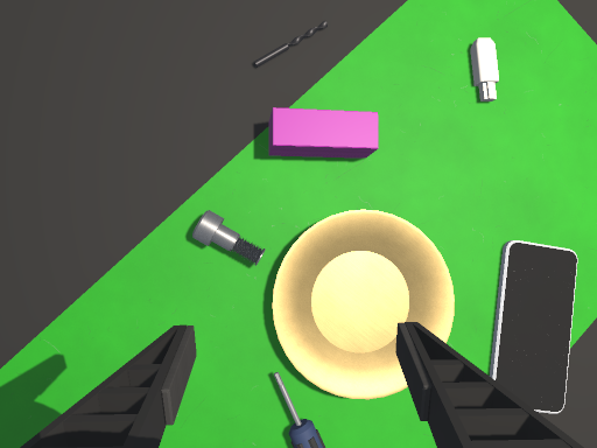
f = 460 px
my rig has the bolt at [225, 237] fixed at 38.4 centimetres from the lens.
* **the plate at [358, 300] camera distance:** 41.4 centimetres
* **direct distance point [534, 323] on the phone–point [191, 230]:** 33 centimetres
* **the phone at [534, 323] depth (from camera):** 43.2 centimetres
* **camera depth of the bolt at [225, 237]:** 38.4 centimetres
